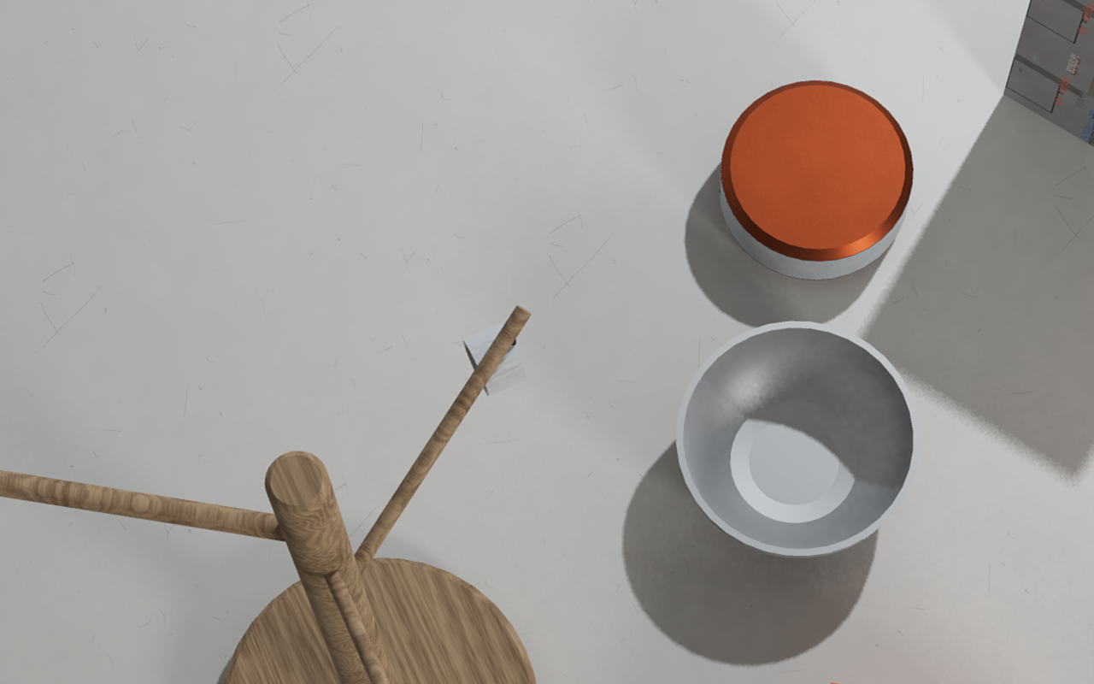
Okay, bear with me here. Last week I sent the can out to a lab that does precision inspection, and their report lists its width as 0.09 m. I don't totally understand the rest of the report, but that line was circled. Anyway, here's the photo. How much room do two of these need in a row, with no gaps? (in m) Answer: That comes to 0.18 m.
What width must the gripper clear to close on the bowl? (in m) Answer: 0.11 m wide.
